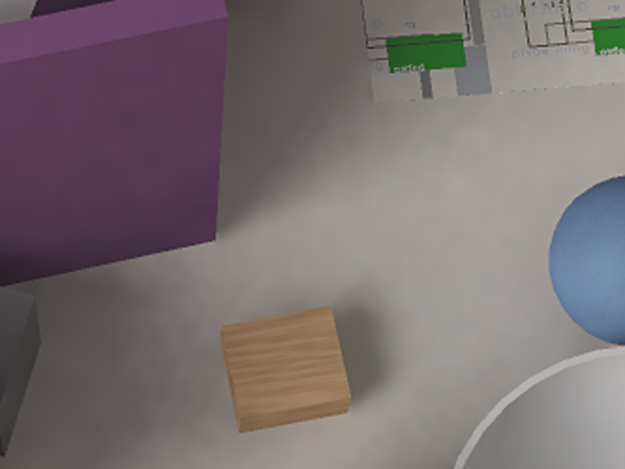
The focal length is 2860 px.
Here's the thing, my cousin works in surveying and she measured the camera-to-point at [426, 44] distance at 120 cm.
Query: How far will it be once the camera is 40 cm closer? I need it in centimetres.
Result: 80 cm
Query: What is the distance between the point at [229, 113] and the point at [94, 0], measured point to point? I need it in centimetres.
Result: approximately 7.5 cm
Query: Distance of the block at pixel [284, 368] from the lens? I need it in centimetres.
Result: approximately 112.6 cm
